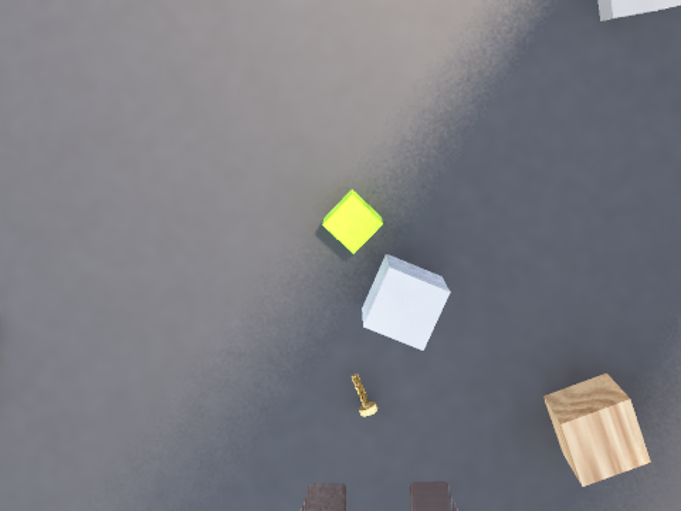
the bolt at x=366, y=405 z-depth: 420 millimeters
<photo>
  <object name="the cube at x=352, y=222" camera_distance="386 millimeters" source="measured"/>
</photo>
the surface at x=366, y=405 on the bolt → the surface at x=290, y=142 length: 142 millimeters
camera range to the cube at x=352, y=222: 386 millimeters
